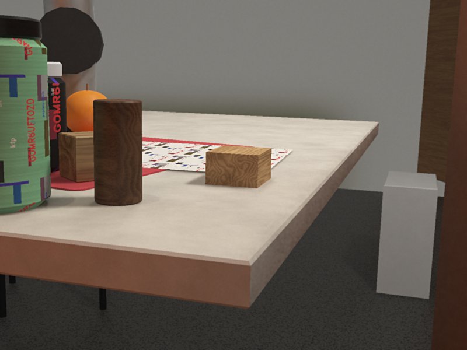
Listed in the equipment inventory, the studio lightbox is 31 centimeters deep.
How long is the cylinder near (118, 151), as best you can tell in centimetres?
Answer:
approximately 8 centimeters
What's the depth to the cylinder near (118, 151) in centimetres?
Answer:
approximately 45.2 centimeters
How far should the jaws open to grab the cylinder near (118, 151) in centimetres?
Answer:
approximately 3.6 centimeters
